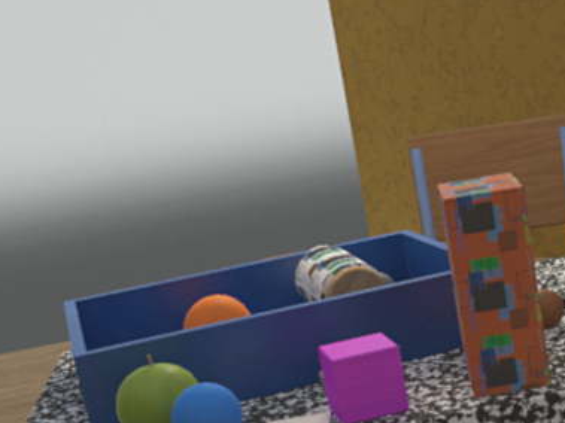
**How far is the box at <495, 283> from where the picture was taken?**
The box at <495, 283> sits about 99.1 centimeters away.

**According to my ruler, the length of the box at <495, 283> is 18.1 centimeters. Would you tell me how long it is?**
You said it's 18.1 centimeters.

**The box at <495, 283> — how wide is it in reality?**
6.7 centimeters

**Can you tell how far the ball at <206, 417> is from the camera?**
It's 95.5 centimeters away.

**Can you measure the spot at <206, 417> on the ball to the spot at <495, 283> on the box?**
Straight line: 25.6 centimeters.

